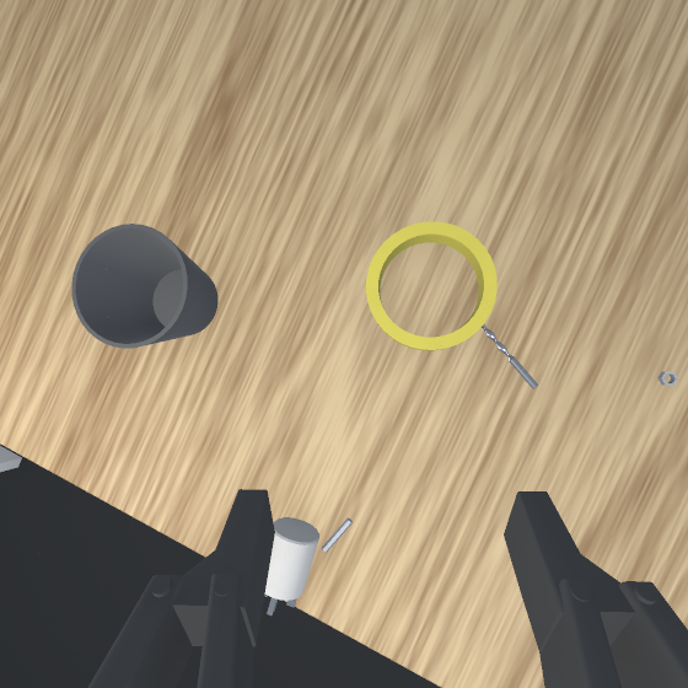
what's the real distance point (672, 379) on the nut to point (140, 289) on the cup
~16.1 in
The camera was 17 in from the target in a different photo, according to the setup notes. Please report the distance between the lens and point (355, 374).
~13.9 in
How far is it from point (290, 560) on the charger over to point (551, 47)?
~17 in
